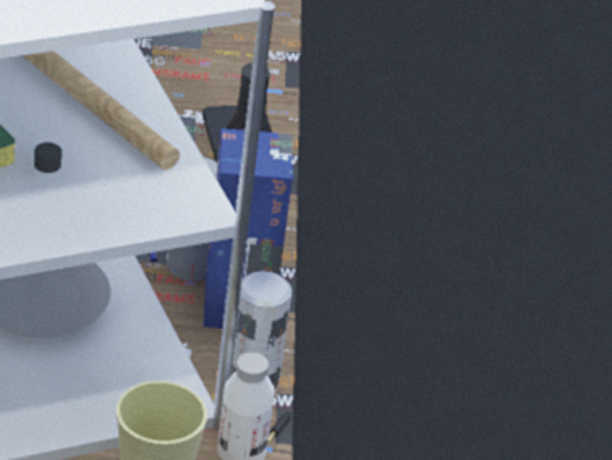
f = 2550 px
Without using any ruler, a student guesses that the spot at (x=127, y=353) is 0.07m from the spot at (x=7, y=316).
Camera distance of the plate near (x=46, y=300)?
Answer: Somewhere near 2.67m.
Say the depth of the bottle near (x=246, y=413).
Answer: About 2.49m from the camera.
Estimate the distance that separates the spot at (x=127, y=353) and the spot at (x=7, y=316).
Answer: About 0.13m apart.
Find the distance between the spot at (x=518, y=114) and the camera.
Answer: I'd estimate 4.45m.
